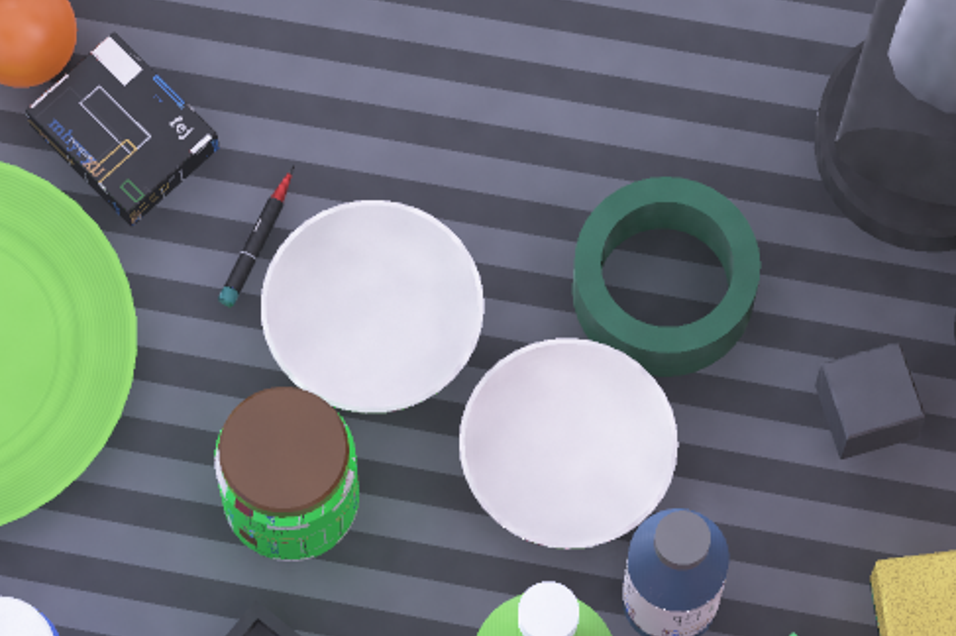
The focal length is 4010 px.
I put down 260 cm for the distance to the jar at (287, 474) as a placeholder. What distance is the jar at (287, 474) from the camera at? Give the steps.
True size ≈ 7.6 cm
Edges: (221, 487), (355, 460)
Size in the image = sqrt((355 - 221)^2 + (487 - 460)^2) = 137 px
Distance = focal length * true size / size in the image = 4010 * 7.6 / 137 = 222.5 cm
